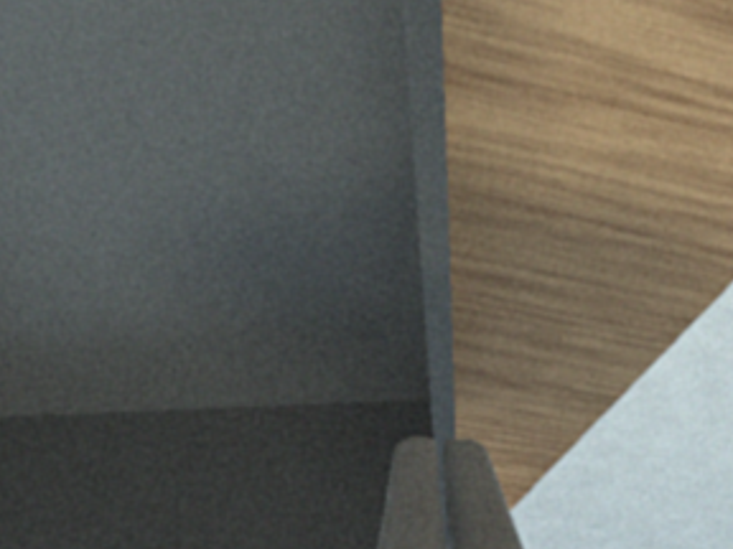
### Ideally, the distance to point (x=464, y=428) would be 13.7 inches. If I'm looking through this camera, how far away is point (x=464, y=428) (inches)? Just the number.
12

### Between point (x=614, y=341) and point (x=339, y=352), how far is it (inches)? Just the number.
3.5

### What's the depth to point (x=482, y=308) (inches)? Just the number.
9.8

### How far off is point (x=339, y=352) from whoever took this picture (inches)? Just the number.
10.4

